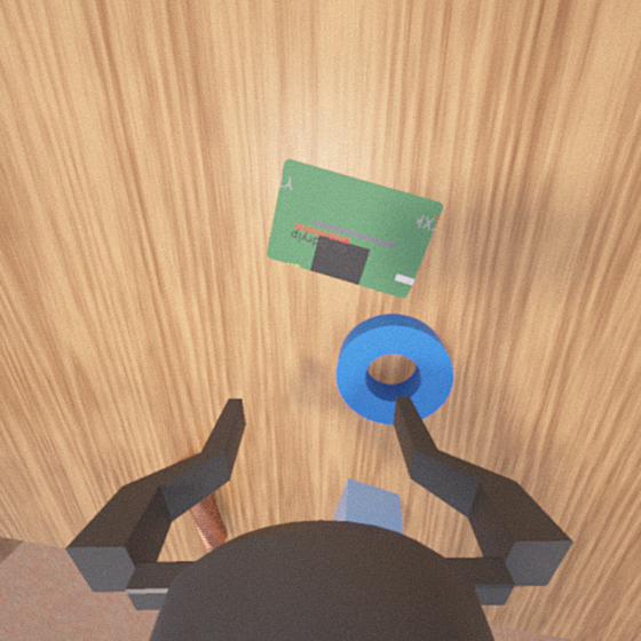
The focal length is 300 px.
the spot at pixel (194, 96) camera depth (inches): 6.1
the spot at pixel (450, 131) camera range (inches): 5.6
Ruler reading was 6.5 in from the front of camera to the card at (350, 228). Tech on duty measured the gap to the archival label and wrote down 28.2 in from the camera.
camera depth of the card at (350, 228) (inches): 6.5
